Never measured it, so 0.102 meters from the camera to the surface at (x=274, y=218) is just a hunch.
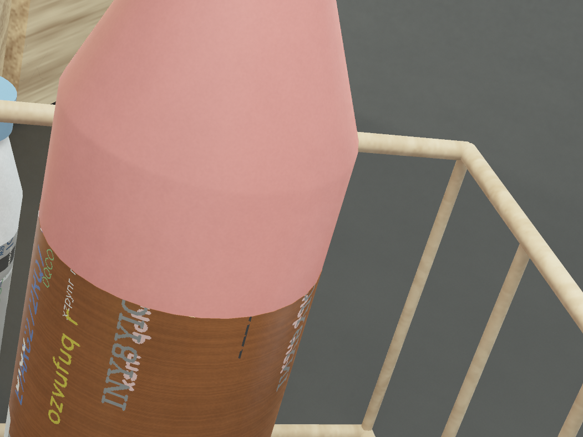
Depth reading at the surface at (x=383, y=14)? Close to 0.917 meters.
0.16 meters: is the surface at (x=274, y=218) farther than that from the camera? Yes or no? Yes
